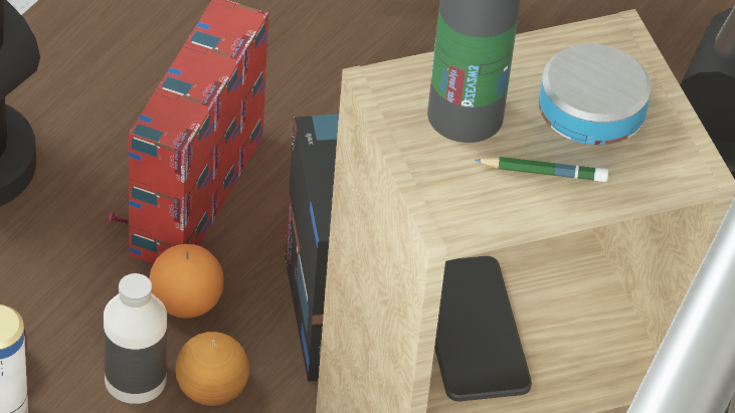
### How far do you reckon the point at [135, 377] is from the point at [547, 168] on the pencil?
0.59 meters

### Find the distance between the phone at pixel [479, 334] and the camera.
2.3 meters

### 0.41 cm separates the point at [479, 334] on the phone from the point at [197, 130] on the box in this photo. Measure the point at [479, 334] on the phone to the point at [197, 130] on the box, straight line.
About 0.41 meters, going by the photo. Is 0.41 cm a typo?

